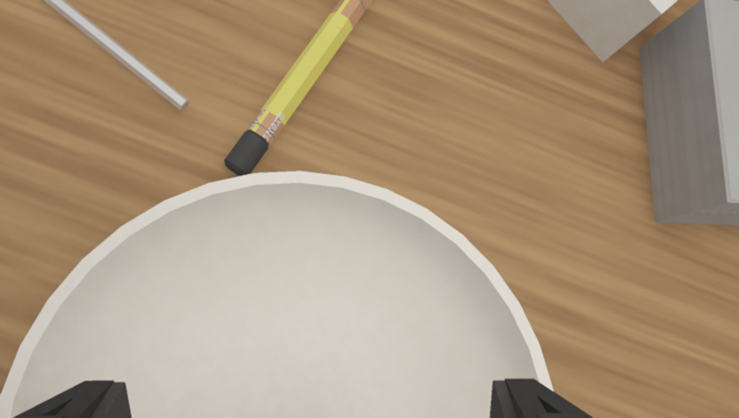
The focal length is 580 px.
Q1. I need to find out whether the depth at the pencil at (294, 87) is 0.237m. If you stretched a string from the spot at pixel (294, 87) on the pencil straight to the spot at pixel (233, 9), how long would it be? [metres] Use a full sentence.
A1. The Euclidean distance from the spot at pixel (294, 87) on the pencil to the spot at pixel (233, 9) measures 0.038m.

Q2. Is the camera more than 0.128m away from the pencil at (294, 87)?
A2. Yes

